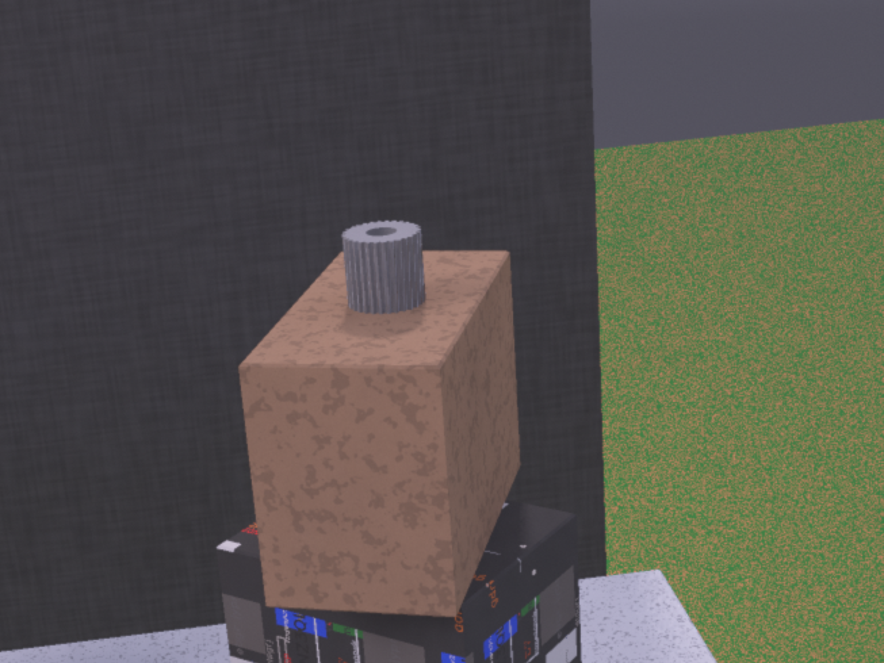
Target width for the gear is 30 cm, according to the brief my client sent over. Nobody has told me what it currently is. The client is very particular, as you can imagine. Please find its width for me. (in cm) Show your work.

Distance from the camera ~ 48.6 cm
Edges: (346, 270), (423, 264)
Apparent span = sqrt((423 - 346)**2 + (270 - 264)**2) = 77 px
Focal length ~ 1710 px
Real span = distance from the camera * apparent span / focal length = 48.6 * 77 / 1710 = 2.2 cm
